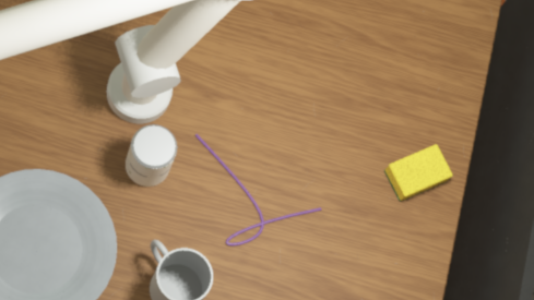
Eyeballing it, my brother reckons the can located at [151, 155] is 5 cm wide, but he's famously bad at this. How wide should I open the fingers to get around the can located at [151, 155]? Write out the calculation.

Depth ≈ 229.9 cm
Opposite edges: (130, 147), (171, 163)
Size in pixels = √((171 - 130)² + (163 - 147)²) = 44 px
Focal length ≈ 1450 px
Physical size = depth · size in pixels / focal length = 229.9 · 44 / 1450 = 7.0 cm
